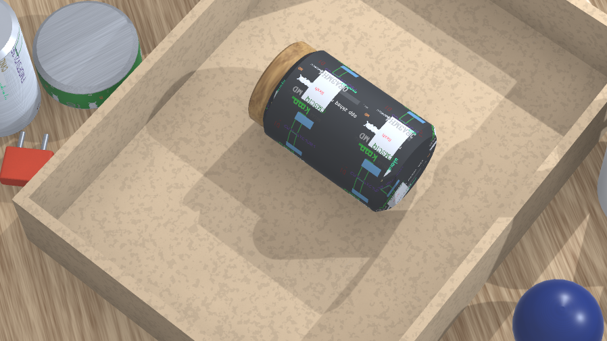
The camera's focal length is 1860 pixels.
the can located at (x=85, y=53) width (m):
0.09
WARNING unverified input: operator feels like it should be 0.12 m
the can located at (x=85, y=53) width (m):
0.09
